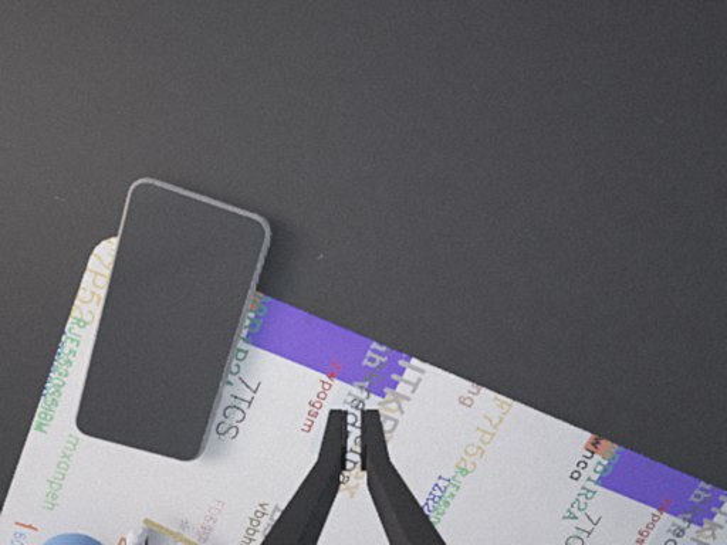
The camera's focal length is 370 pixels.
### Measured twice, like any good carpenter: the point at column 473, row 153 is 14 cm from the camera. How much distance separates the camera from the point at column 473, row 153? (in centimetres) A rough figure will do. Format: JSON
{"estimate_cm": 14}

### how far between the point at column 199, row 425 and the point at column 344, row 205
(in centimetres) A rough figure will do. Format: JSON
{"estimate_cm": 11}

